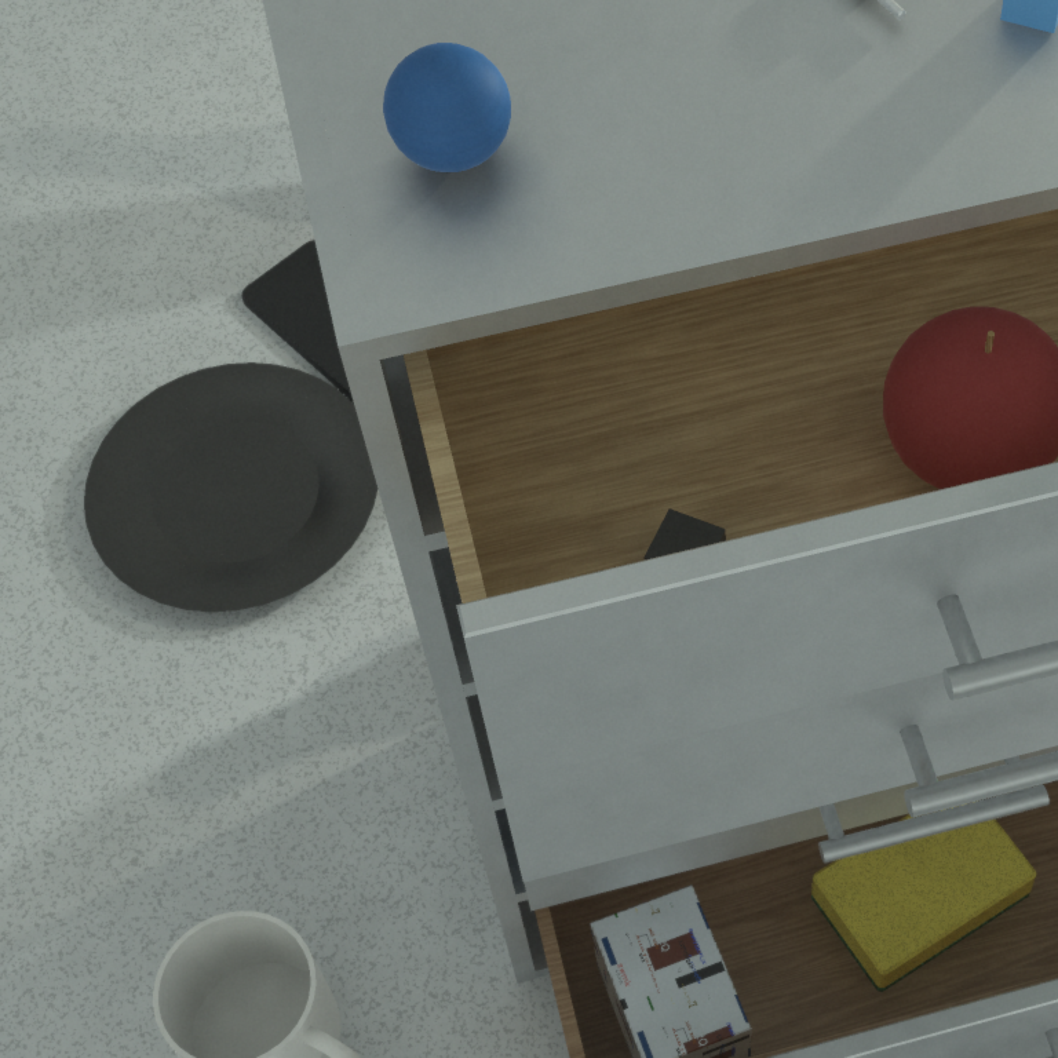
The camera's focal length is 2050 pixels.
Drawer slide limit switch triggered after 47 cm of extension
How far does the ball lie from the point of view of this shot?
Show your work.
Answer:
Physical size ≈ 4.2 cm
Opposite edges: (383, 107), (510, 107)
Size in pixels = 510 - 383 = 127 px
Distance = focal length · physical size / size in pixels = 2050 · 4.2 / 127 = 67.8 cm
